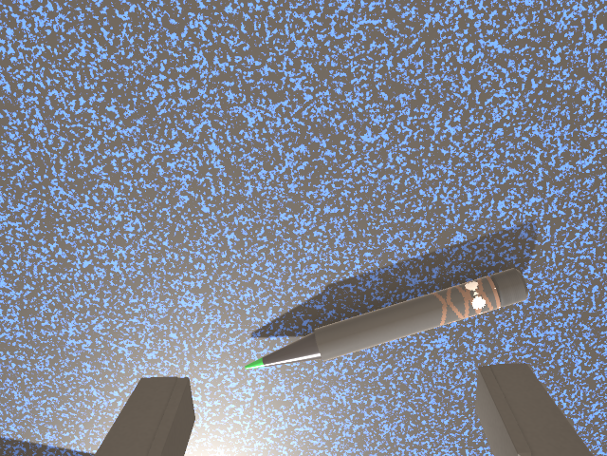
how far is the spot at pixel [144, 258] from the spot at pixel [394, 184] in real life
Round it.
3 in
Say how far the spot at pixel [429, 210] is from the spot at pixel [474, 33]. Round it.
2 in
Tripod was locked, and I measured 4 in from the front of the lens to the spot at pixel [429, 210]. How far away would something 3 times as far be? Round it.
12 in
